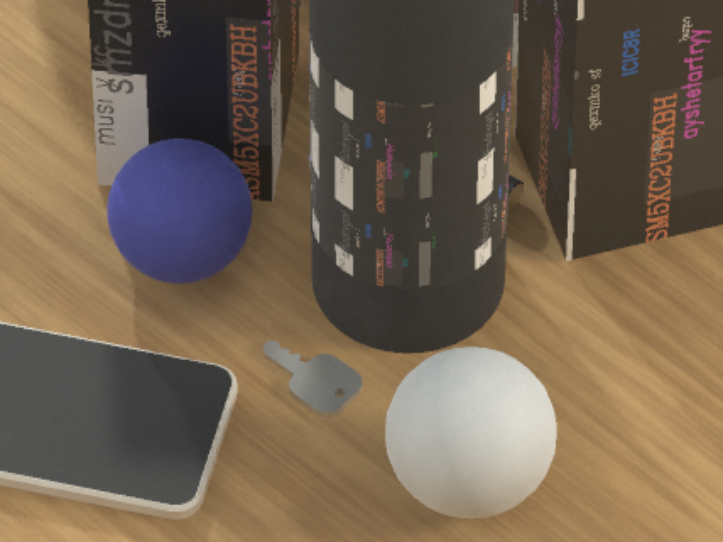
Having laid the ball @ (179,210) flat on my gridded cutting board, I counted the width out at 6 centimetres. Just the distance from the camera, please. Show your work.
Real size = 6.0 cm (your figure)
Edge pixels: (107, 211), (250, 211)
Apparent size = 250 - 107 = 143 px
Focal length: about 5880 px
Distance = focal length * real size / apparent size = 5880 * 6.0 / 143 = 246.7 cm
